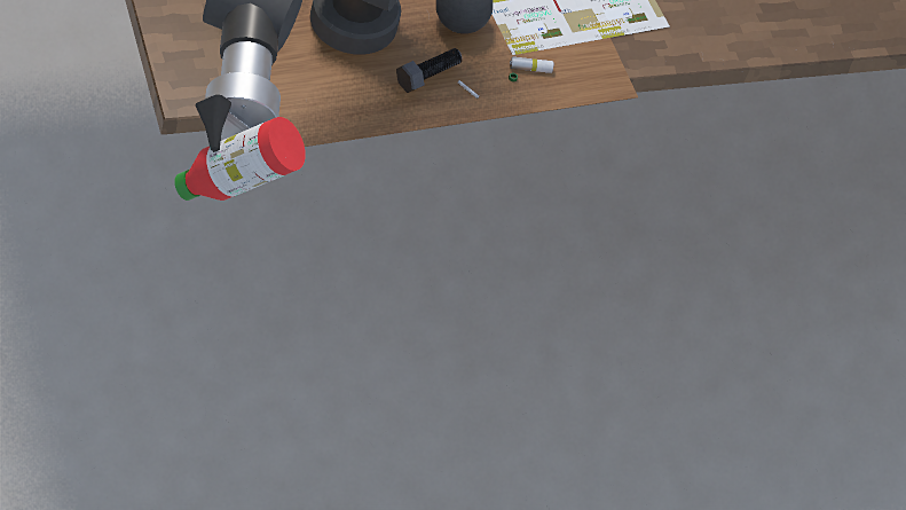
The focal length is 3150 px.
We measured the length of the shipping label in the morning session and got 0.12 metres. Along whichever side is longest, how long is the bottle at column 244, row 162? 0.15 metres
